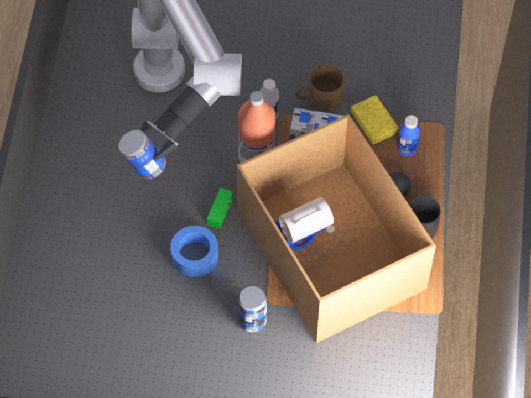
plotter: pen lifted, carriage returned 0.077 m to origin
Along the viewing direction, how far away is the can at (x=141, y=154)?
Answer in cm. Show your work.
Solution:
Physical span ≈ 12.4 cm
Edge pixels: (124, 135), (159, 173)
Span in the image = √((159 - 124)² + (173 - 135)²) = 52 px
Focal length ≈ 1630 px
Depth = focal length × physical span / span in the image = 1630 × 12.4 / 52 = 388.7 cm
